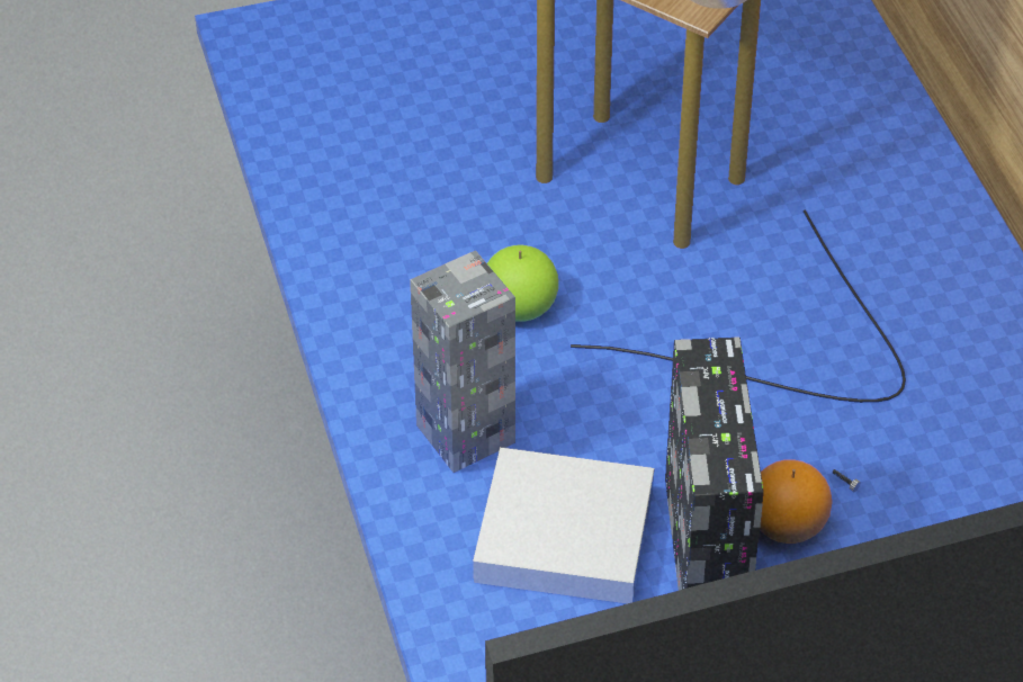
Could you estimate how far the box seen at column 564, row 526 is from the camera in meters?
2.34 m

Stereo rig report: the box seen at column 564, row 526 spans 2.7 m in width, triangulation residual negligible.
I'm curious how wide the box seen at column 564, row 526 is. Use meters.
Roughly 0.15 m. The 2.7 m figure must have the wrong number or unit.

